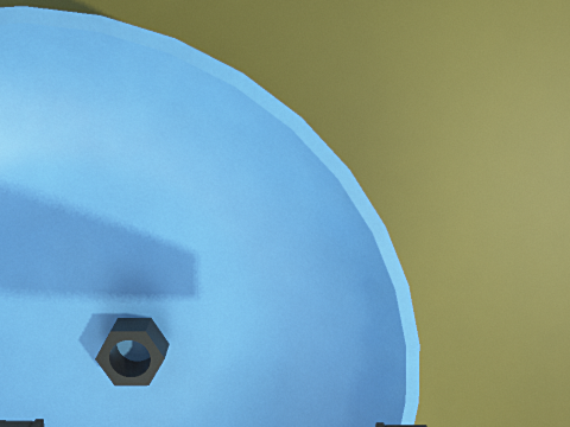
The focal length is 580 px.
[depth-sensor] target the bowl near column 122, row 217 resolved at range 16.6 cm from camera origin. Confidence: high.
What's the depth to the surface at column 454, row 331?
In camera coordinates, the surface at column 454, row 331 has a depth of 18.5 cm.
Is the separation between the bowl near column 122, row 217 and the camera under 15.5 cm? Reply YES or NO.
NO
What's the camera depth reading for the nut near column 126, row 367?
Seen from the camera, the nut near column 126, row 367 lies at a depth of 17.4 cm.
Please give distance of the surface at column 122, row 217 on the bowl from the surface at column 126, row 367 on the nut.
The Euclidean distance from the surface at column 122, row 217 on the bowl to the surface at column 126, row 367 on the nut measures 4.6 cm.
